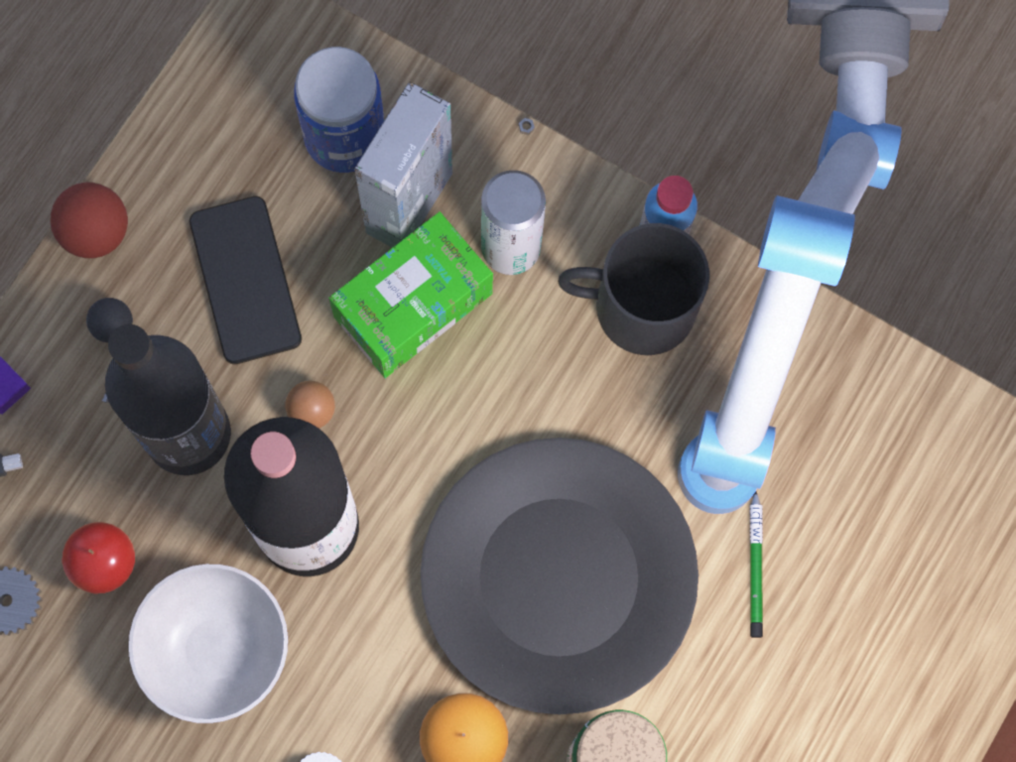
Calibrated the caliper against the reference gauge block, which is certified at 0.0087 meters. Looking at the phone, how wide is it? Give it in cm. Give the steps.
Distance from the camera ~ 175.1 cm
Endpoints: (207, 290), (283, 270)
Size in the image = sqrt((283 - 207)**2 + (290 - 270)**2) = 79 px
Focal length ~ 1980 px
Actual size = distance from the camera * size in the image / focal length = 175.1 * 79 / 1980 = 7.0 cm
